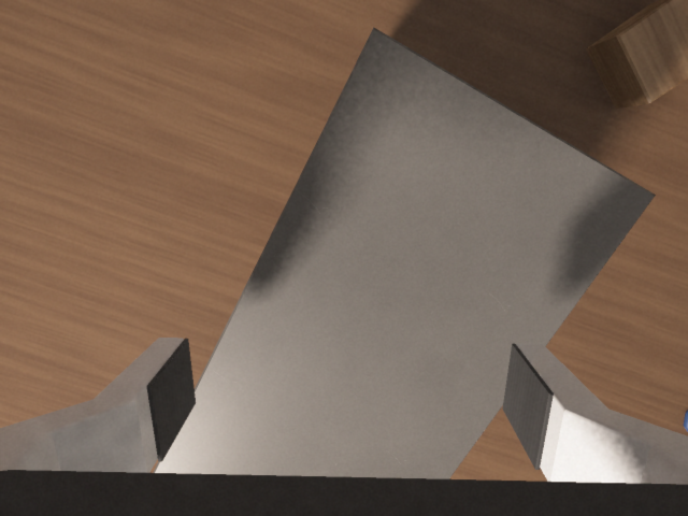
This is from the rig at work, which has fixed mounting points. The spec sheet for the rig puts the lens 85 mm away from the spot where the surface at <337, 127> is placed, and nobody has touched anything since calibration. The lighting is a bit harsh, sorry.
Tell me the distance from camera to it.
85 mm
